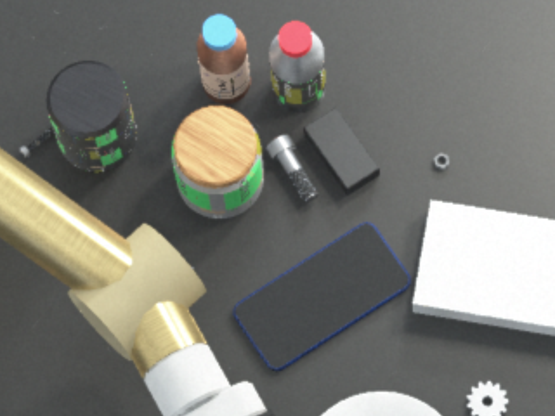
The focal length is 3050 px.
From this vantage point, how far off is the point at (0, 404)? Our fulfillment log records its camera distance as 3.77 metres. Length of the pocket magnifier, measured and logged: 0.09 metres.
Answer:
No need to estimate: it's 3.77 metres.
